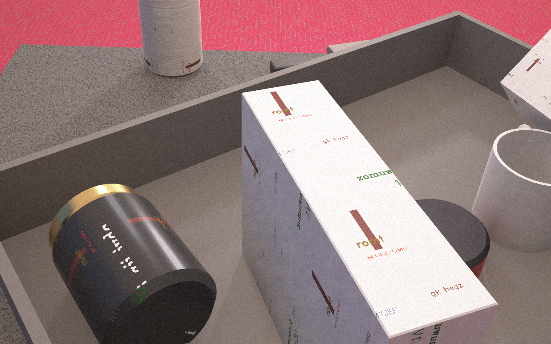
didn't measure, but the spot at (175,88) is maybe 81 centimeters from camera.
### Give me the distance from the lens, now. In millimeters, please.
739 mm

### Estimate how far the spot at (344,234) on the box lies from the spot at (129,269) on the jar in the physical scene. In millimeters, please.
157 mm

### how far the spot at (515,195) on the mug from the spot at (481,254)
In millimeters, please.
63 mm

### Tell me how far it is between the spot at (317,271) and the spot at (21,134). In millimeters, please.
441 mm

